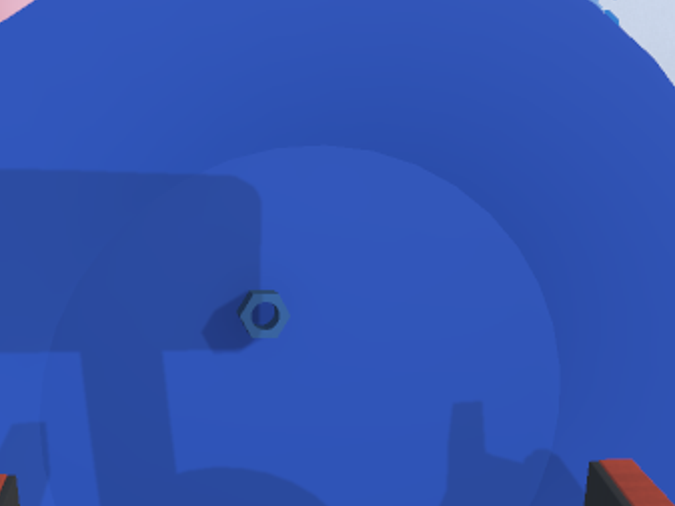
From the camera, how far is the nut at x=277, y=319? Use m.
Around 0.2 m.

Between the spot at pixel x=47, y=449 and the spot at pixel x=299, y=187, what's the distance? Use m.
That's roughly 0.079 m.

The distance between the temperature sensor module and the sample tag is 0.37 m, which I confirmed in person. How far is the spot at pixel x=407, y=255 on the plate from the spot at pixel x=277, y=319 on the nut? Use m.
My estimate is 0.033 m.

